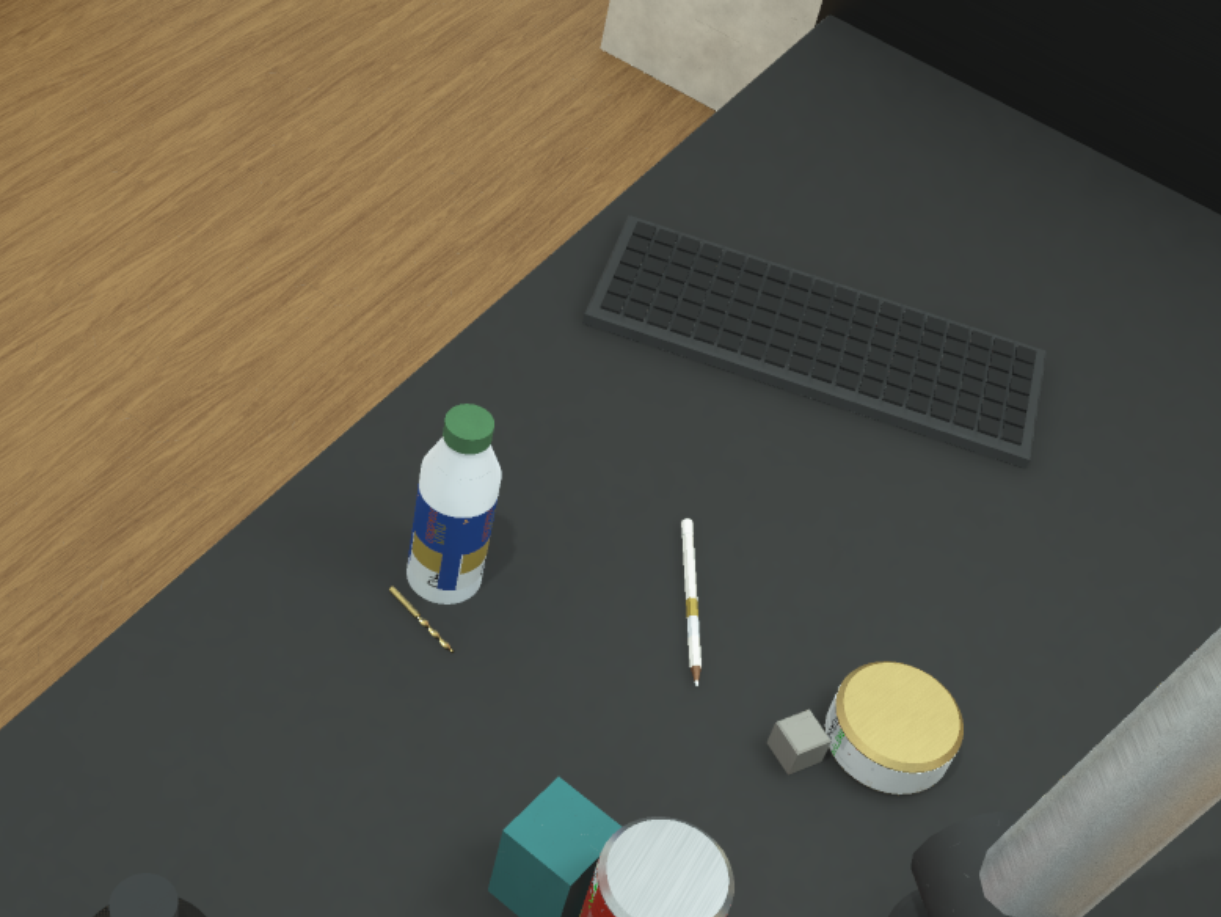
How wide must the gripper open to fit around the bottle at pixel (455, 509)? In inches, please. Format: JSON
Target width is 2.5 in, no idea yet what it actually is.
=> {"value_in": 1.9}
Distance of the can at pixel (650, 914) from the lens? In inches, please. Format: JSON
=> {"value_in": 35.5}
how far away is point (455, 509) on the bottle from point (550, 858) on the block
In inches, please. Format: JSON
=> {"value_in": 9.2}
